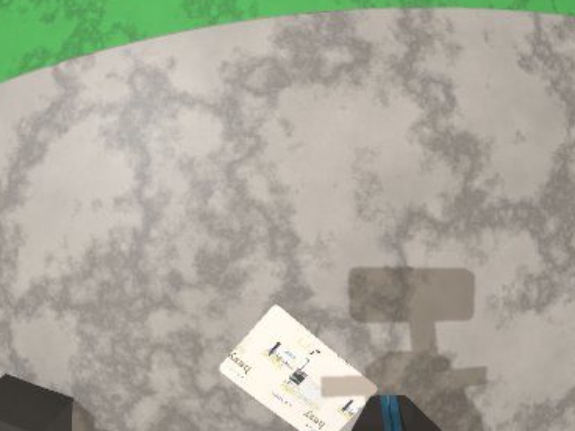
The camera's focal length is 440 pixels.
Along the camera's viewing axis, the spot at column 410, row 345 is 26 cm out.
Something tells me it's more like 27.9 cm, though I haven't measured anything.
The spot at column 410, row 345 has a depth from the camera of 26 cm.
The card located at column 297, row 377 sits 25.5 cm from the camera.
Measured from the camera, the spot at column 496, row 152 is 26 cm away.
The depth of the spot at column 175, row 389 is 25.1 cm.
